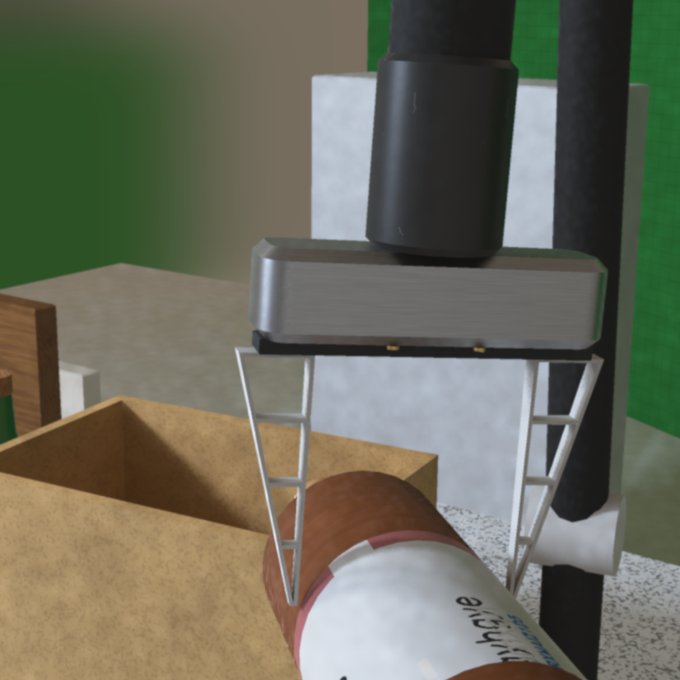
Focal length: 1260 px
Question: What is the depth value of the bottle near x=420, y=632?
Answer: 41.7 centimeters.

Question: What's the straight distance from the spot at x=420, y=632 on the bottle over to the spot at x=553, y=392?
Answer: 46.6 centimeters.

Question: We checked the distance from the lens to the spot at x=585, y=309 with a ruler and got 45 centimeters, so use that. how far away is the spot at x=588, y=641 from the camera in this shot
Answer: 86.3 centimeters.

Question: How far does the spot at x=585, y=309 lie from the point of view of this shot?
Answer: 45 centimeters.

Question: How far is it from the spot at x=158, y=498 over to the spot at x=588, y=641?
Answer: 36.1 centimeters.

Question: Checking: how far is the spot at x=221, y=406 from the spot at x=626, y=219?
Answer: 245.4 centimeters.

